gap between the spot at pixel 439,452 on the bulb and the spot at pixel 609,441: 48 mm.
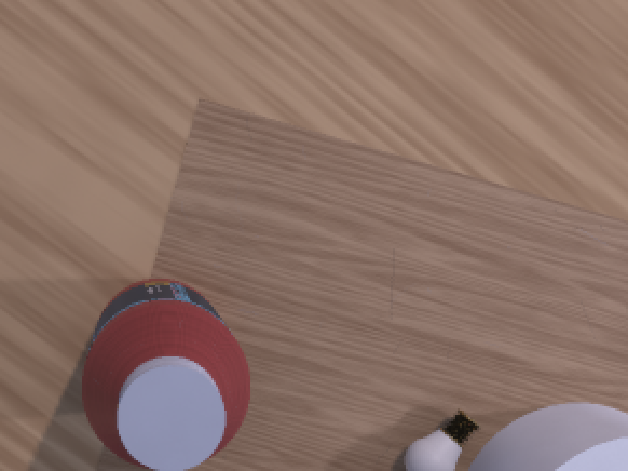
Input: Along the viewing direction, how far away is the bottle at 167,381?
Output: Relative to the camera, the bottle at 167,381 sits at a depth of 166 mm.
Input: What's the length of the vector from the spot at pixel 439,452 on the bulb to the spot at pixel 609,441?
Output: Going straight from the spot at pixel 439,452 on the bulb to the spot at pixel 609,441 covers 48 mm.
